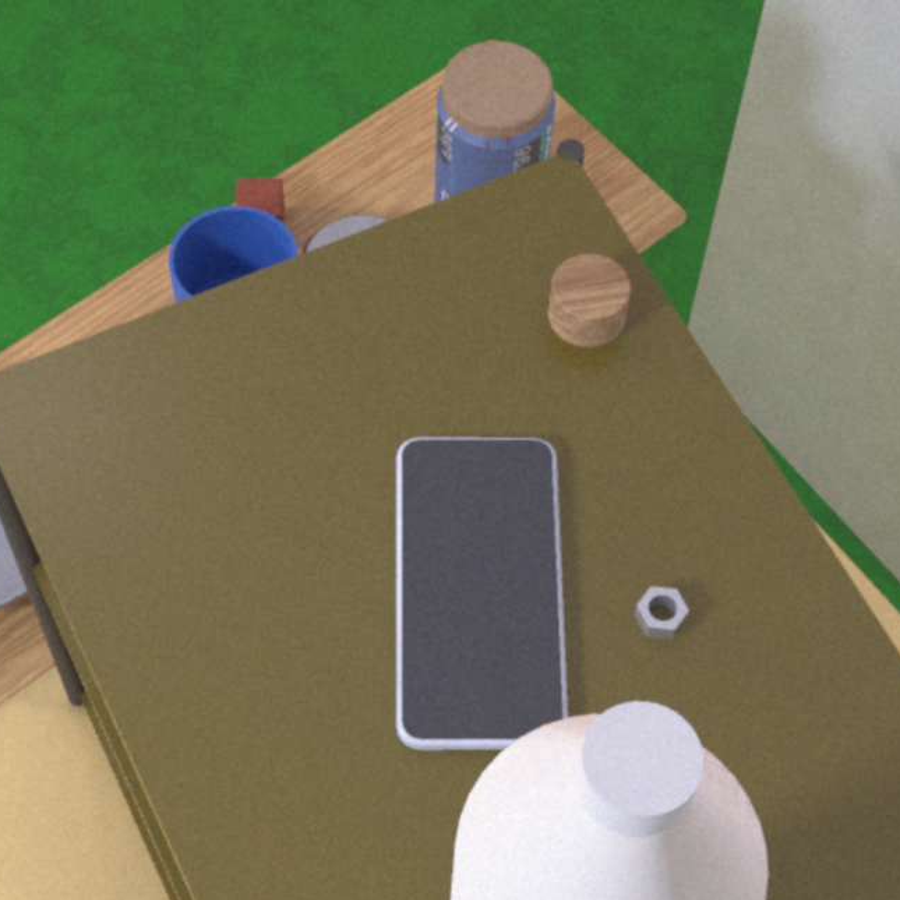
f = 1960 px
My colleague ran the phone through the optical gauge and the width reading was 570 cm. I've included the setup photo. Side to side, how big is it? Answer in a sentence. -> It looks closer to 7 cm, so I'd double-check that 570 cm.
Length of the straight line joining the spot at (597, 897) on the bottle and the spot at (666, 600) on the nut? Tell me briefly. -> Estimated: 34.5 cm.
